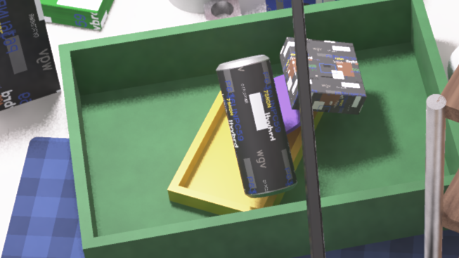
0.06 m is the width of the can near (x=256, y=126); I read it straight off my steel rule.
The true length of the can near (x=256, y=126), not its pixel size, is 0.15 m.
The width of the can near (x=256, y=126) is 0.06 m.
